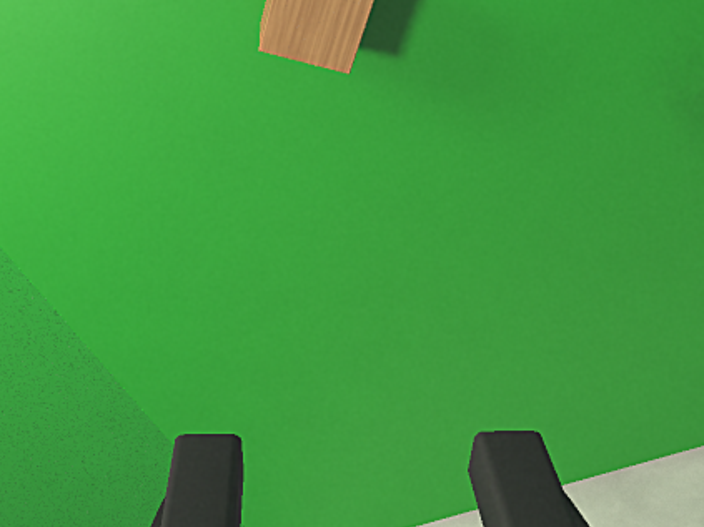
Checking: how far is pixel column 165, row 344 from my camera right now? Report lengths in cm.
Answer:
52 centimetres
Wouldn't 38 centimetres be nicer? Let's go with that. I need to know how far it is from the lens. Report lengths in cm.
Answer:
52 centimetres
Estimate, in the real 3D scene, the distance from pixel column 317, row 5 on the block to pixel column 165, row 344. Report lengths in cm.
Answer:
29.7 centimetres
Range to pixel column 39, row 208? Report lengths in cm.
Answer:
43.8 centimetres
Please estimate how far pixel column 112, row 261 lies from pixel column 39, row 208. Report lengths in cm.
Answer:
6.2 centimetres
